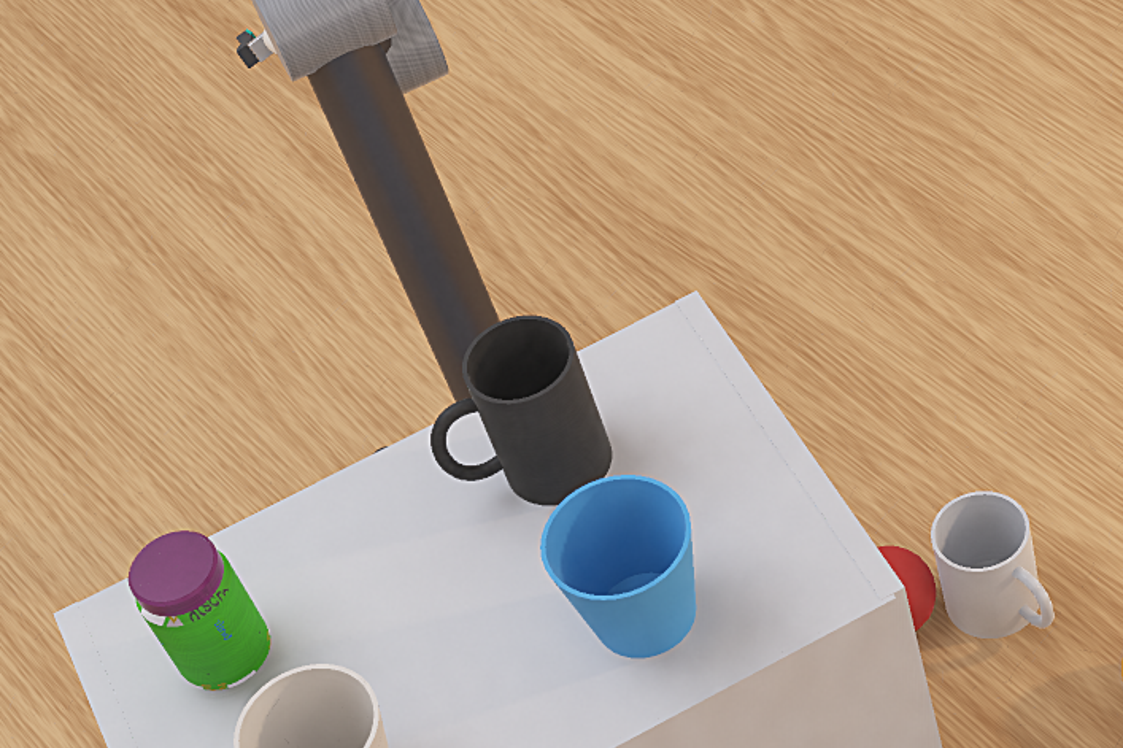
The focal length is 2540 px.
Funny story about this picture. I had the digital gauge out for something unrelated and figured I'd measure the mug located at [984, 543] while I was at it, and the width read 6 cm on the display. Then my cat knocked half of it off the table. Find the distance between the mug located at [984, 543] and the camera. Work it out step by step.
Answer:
Real span = 6.0 cm (given)
Edge pixels: (940, 575), (1032, 554)
Span in the image = sqrt((1032 - 940)**2 + (575 - 554)**2) = 94 px
Distance from the camera = focal length * real span / span in the image = 2540 * 6.0 / 94 = 162.1 cm
